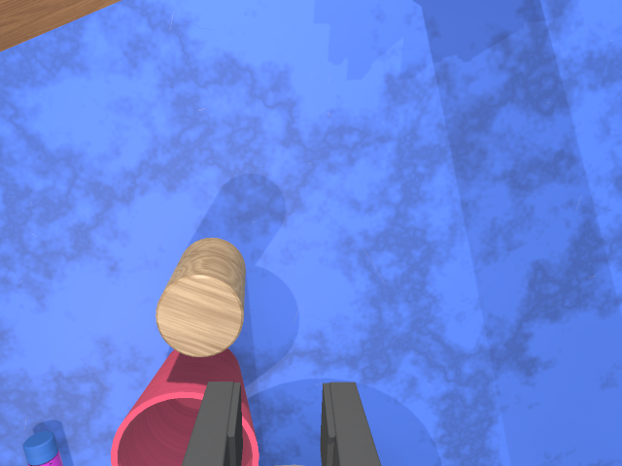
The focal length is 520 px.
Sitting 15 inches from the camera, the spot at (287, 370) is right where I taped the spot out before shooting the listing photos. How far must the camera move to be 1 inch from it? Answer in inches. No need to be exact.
14
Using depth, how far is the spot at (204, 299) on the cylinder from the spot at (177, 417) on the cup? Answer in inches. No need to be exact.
5
